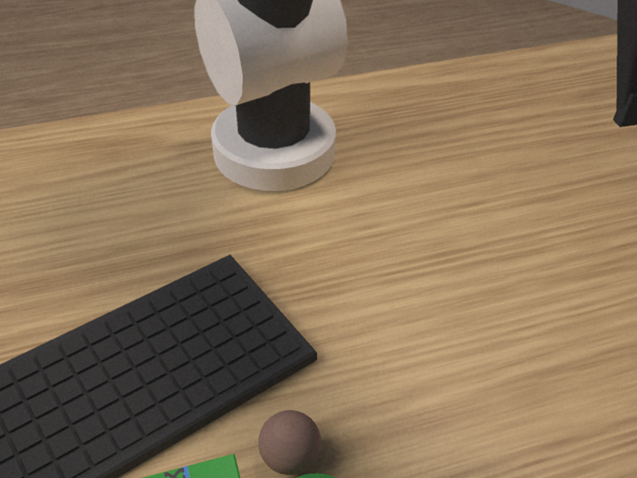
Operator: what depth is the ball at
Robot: 42.3 cm
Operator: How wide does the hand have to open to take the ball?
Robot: 4.1 cm
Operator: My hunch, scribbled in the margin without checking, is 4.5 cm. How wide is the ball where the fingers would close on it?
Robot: 4.1 cm
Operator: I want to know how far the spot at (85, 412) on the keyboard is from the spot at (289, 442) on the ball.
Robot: 15.2 cm
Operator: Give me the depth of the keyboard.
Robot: 46.3 cm
